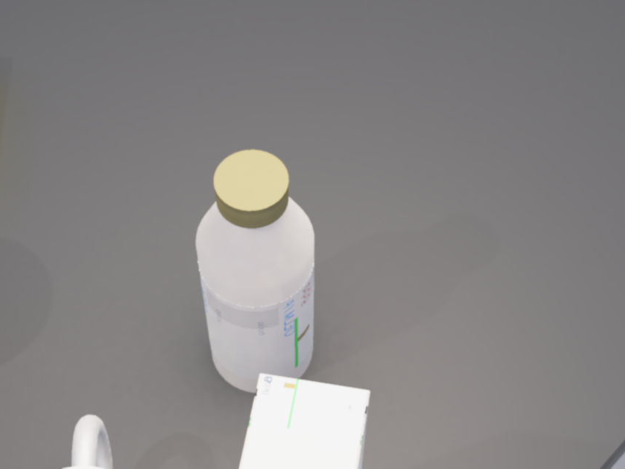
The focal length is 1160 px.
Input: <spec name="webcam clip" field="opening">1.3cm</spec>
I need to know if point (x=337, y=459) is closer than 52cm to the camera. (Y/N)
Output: Y
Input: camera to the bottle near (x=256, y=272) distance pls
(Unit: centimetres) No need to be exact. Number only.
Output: 48
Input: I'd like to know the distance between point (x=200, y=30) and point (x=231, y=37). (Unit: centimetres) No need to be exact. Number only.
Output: 2
